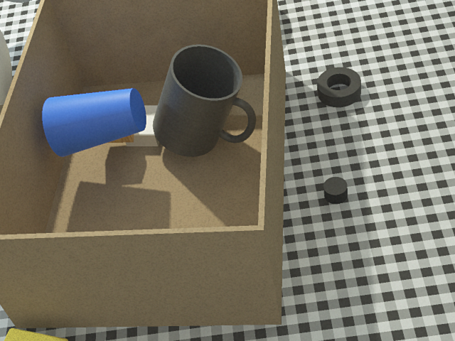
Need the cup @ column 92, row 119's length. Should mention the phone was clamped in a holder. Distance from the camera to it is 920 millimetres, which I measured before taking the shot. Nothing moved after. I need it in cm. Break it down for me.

Depth = 92.0 cm (as stated)
Opposite edges: (44, 131), (142, 100)
Span in the image = sqrt((142 - 44)**2 + (131 - 100)**2) = 103 px
Focal length ~ 770 px
Physical span = depth * span in the image / focal length = 92.0 * 103 / 770 = 12.3 cm
